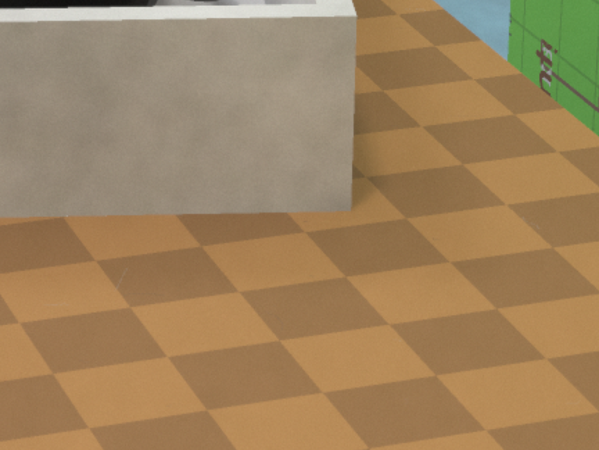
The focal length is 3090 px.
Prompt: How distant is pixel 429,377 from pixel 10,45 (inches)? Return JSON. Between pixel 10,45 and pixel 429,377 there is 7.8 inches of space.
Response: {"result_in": 7.8}

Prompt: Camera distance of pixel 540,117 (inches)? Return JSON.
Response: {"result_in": 47.6}

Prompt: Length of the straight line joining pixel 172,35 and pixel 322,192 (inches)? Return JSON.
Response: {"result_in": 3.2}

